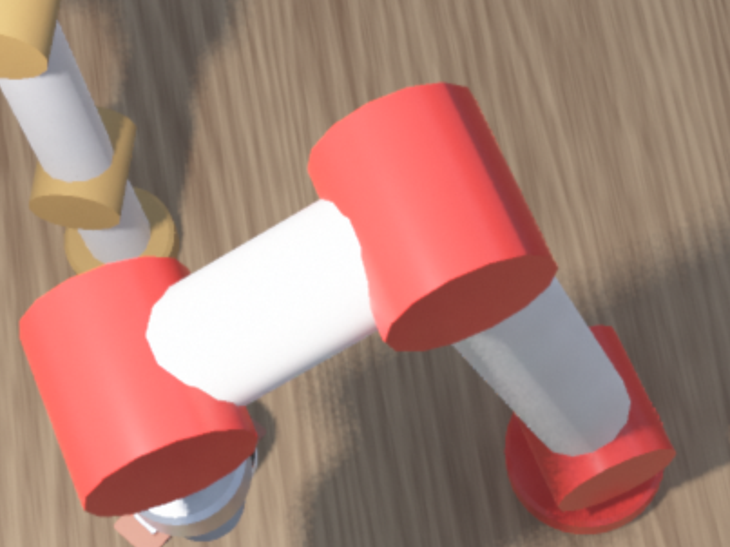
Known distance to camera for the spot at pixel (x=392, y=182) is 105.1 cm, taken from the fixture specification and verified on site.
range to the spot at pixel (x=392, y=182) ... 105.1 cm
